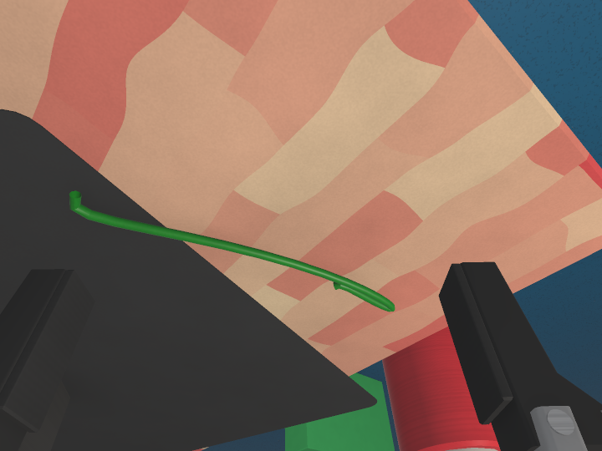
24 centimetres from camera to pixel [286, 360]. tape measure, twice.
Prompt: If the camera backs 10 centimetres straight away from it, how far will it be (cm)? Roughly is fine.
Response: 34 centimetres

